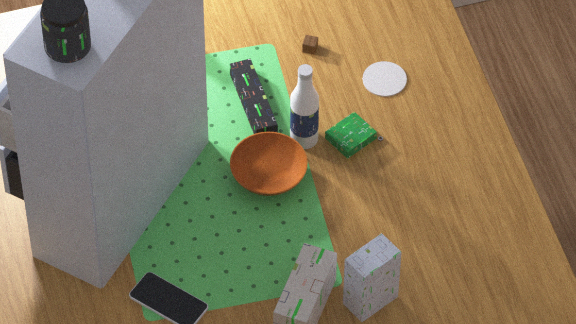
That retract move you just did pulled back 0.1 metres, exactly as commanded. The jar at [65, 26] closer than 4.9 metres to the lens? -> yes
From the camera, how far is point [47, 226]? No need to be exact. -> 4.7 metres
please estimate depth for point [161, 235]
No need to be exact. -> 4.8 metres
